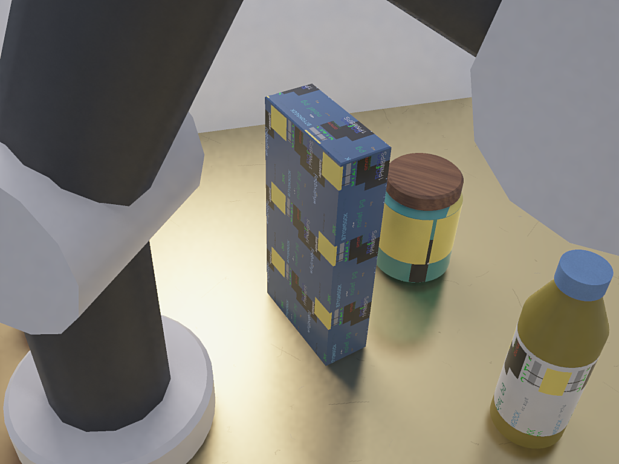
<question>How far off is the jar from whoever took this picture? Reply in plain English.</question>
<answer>0.549 m.</answer>
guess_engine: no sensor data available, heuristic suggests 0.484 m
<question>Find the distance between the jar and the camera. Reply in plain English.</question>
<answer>It's 0.549 m away.</answer>
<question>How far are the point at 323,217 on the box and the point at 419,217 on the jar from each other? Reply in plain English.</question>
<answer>roughly 0.125 m</answer>
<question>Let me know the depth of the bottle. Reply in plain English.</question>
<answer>It's about 0.421 m away.</answer>
